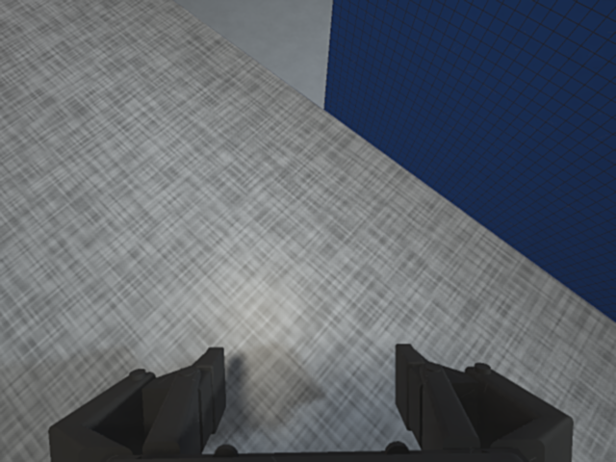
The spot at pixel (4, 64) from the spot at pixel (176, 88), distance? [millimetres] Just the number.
109

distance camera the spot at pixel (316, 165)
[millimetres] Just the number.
178

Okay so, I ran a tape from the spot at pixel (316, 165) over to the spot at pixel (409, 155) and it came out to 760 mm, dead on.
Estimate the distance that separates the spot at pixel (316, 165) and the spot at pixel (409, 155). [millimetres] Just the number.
760

